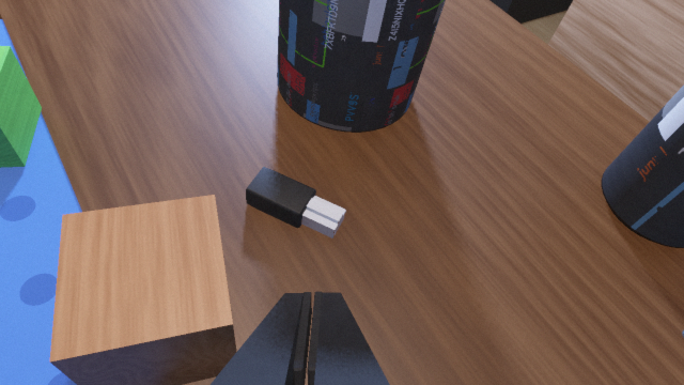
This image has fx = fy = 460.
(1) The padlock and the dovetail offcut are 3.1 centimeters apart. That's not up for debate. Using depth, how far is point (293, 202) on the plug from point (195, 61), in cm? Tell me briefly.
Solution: approx 11.4 centimeters
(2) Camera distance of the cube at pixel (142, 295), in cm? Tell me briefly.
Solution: Close to 12.5 centimeters.
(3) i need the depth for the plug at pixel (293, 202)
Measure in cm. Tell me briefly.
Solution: Approximately 18.9 centimeters.
